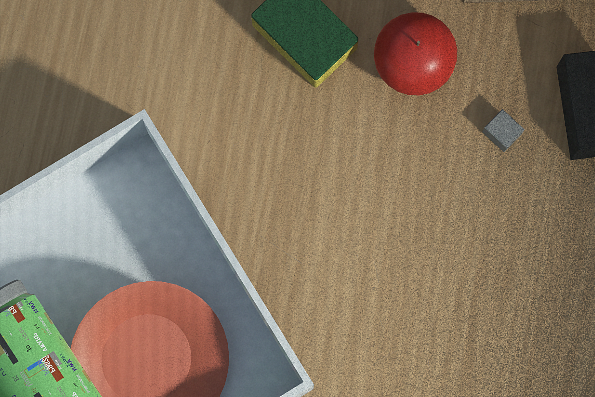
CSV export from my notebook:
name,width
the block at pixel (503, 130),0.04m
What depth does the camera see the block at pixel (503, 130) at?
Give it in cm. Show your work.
Physical size = 4.0 cm (from the question)
Opposite edges: (491, 120), (514, 141)
Apparent size = √((514 - 491)² + (141 - 120)²) = 31 px
Focal length ≈ 1870 px
Distance from the camera = focal length × physical size / apparent size = 1870 × 4.0 / 31 = 241.3 cm
